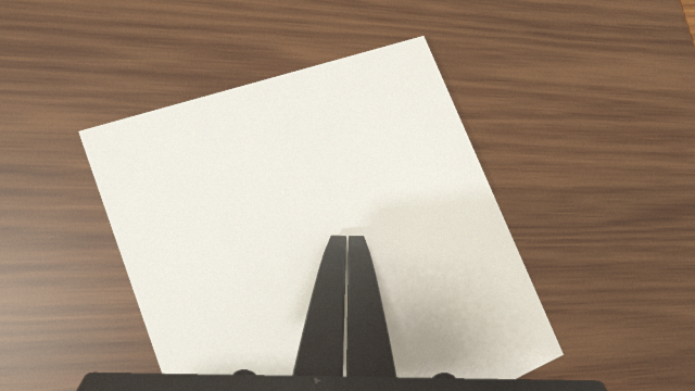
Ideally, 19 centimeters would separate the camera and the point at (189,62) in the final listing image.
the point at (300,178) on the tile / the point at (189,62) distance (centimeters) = 4.8
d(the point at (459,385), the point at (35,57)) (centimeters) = 14.6
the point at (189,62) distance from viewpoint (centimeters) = 18.1
